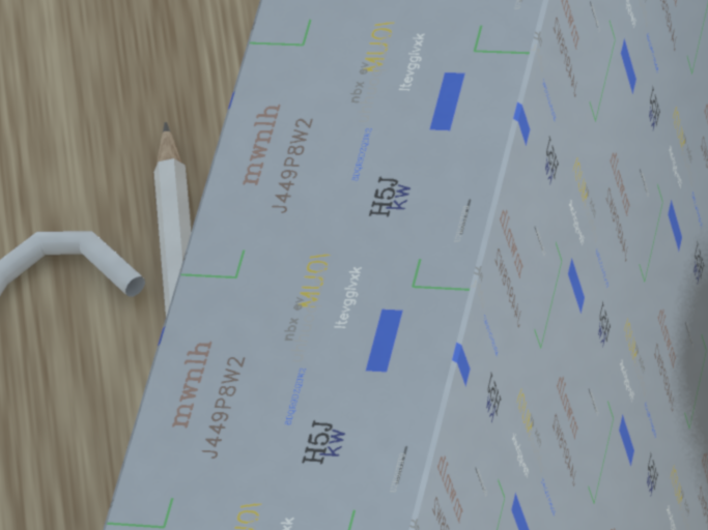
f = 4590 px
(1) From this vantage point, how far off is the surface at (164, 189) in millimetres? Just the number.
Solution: 1141
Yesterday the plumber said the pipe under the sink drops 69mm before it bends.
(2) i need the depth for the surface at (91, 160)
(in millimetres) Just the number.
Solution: 1162
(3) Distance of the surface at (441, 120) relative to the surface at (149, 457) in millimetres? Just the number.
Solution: 88
